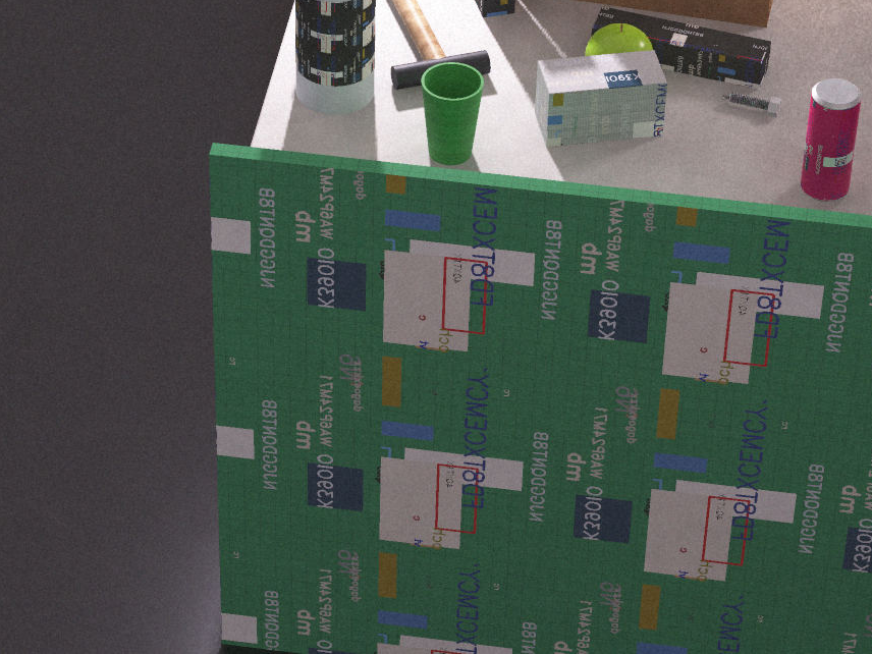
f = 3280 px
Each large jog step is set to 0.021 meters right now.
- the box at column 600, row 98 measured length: 0.14 meters
